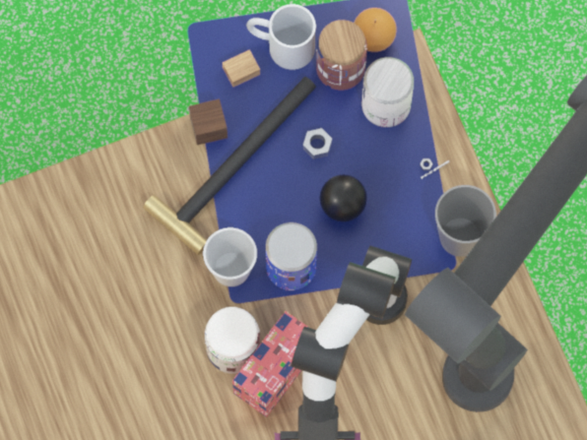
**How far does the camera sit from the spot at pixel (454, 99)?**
14.8 feet

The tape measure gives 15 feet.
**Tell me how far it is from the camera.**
15 feet

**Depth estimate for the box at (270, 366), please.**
12.1 feet

